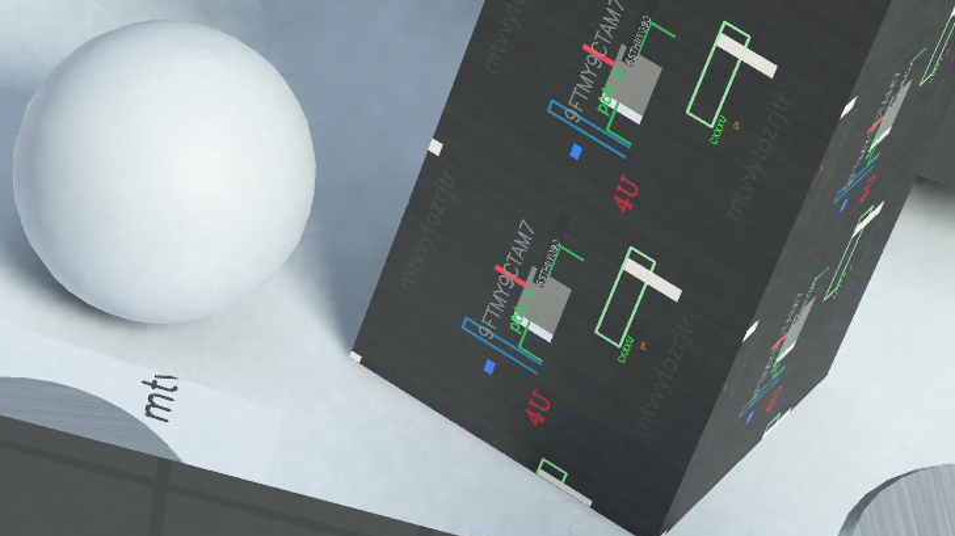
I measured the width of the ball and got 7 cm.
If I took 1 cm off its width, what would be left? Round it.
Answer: 6 cm
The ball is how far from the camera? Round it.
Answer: Approx. 134 cm
